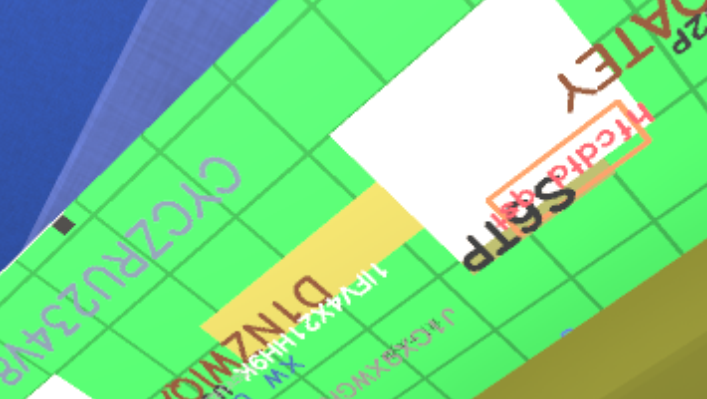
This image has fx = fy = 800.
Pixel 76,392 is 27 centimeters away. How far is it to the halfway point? It works out to 13.5 centimeters.
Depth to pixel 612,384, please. 24.5 centimeters from the camera.
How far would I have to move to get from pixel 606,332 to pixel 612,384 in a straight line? I get 2 centimeters.
